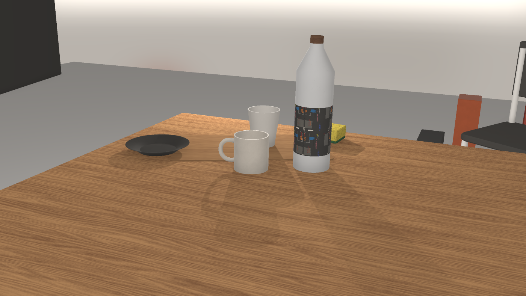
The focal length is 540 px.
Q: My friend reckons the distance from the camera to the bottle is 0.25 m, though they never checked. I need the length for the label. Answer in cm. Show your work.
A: Distance ~ 122.8 cm
Endpoints: (311, 172), (316, 35)
Size in pixels = sqrt((316 - 311)**2 + (172 - 35)**2) = 137 px
Physical size = distance * size in pixels / focal length = 122.8 * 137 / 540 = 31.2 cm
